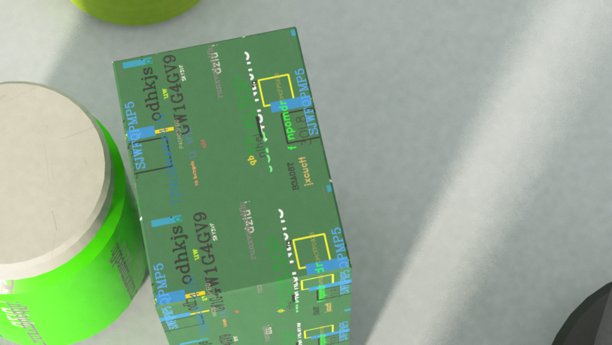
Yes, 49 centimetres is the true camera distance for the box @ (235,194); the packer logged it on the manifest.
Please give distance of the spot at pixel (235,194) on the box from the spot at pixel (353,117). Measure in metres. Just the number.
0.18
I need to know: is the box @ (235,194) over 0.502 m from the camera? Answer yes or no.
no
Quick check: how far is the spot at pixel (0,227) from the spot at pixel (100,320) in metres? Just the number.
0.086
